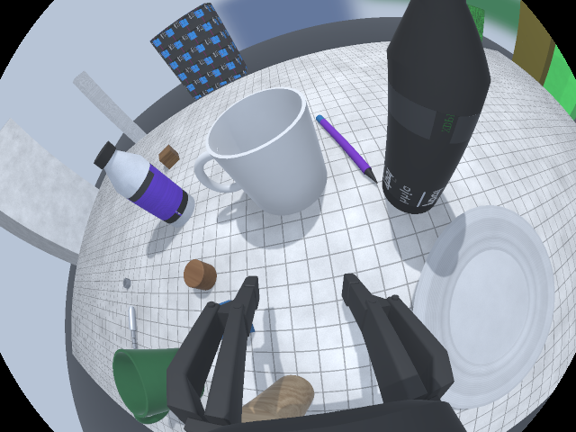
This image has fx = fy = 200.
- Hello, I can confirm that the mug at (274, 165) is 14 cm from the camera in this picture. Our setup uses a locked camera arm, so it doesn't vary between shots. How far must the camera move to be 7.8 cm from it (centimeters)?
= 6.2
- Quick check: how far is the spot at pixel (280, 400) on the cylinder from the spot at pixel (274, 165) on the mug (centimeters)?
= 16.4
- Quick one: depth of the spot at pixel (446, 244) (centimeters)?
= 12.7
